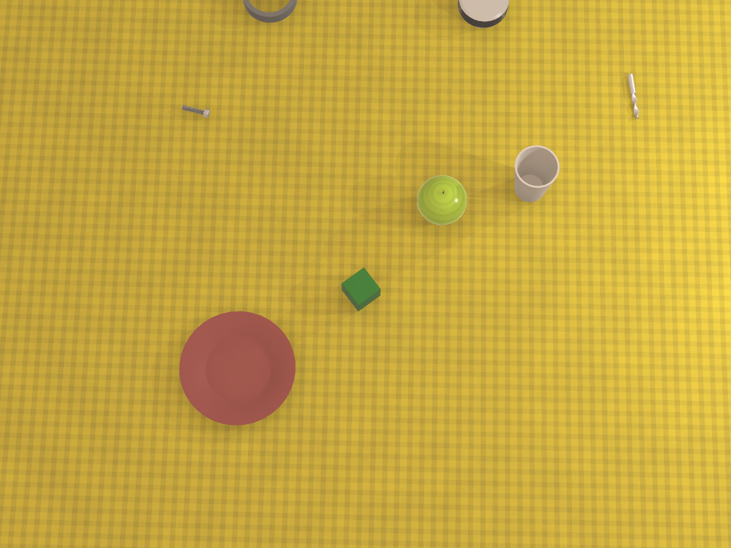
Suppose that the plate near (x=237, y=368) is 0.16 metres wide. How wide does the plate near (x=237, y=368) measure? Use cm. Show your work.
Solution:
Physical size ≈ 16.0 cm (given)
No estimate is needed, so the answer is 16.0 cm.
